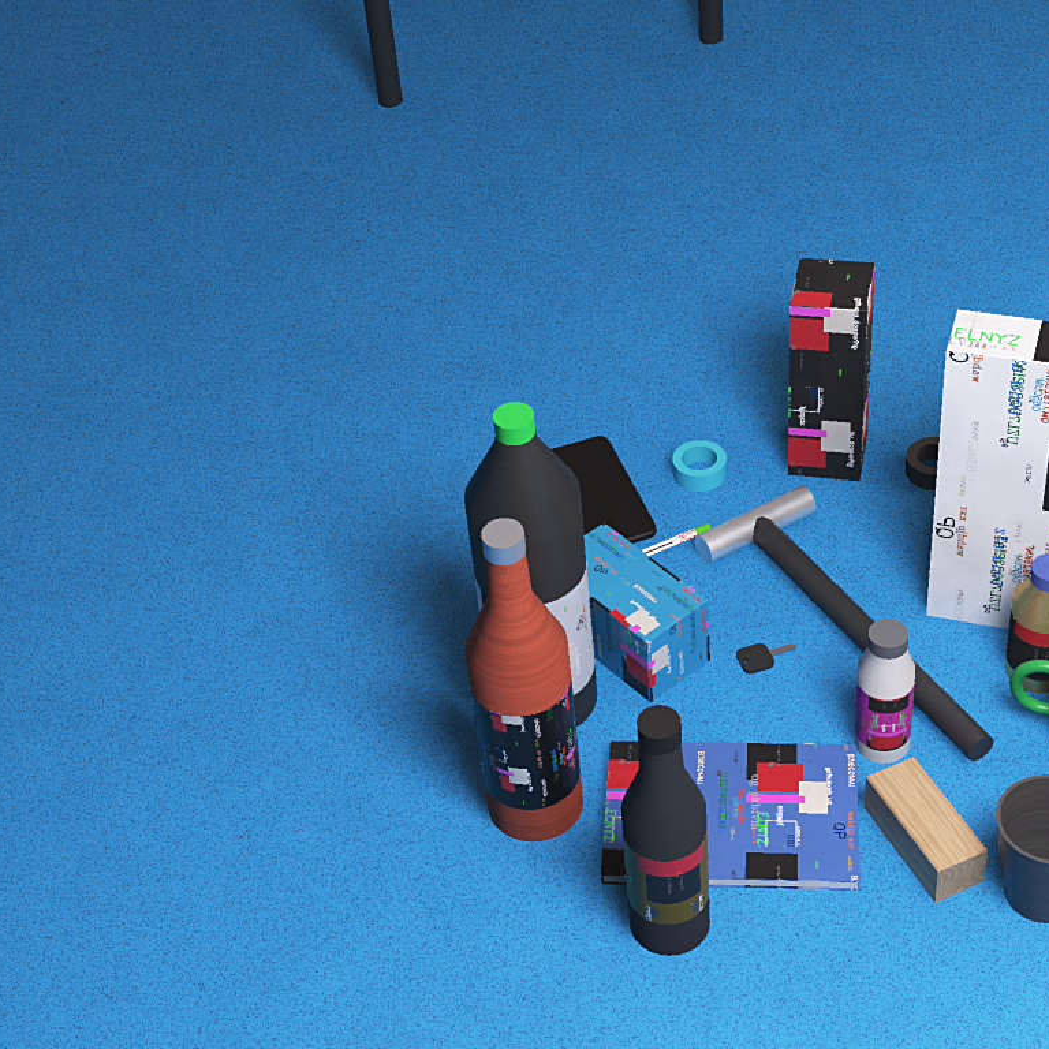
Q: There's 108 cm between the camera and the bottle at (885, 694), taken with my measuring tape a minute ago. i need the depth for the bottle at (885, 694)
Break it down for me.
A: Depth = 108.0 cm (from the question)
Answer: 108.0 cm
